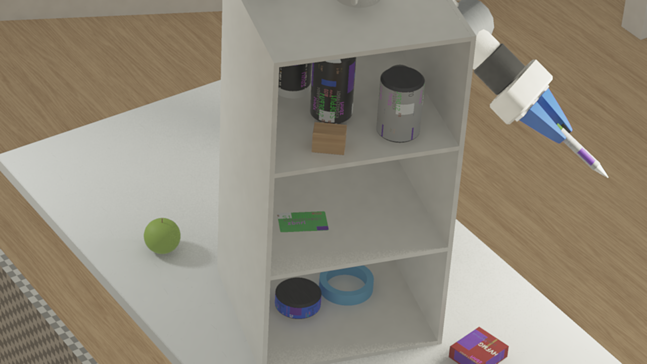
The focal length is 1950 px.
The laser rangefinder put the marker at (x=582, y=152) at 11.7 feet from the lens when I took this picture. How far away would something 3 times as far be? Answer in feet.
35.1
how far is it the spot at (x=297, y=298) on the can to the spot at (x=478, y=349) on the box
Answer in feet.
1.1
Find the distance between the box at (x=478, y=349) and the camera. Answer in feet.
11.5
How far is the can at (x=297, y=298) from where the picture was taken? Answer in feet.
11.7
